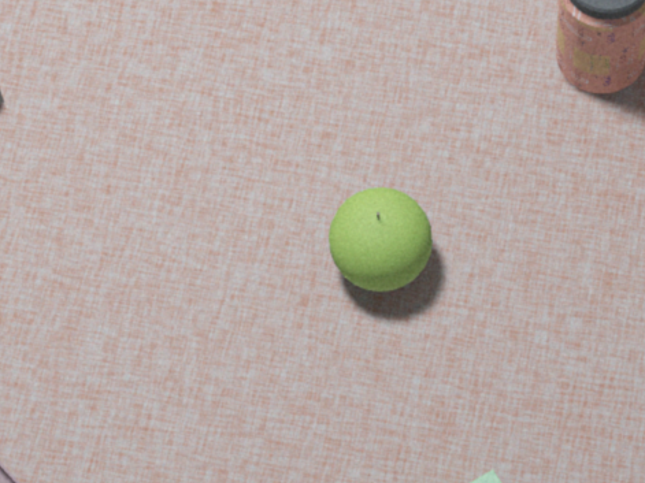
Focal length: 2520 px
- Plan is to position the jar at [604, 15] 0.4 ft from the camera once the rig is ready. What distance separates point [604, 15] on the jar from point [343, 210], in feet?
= 0.8
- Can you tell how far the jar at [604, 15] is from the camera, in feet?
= 6.2
